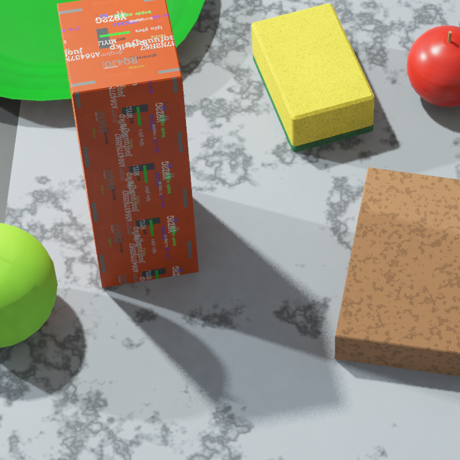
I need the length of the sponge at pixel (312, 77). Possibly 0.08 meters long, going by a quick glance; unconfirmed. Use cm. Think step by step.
Depth: about 151.6 cm
Opposite edges: (286, 14), (340, 140)
Size in the image = sqrt((340 - 286)^2 + (140 - 14)^2) = 137 px
Focal length: about 2080 px
Physical size = depth * size in the image / focal length = 151.6 * 137 / 2080 = 10.0 cm
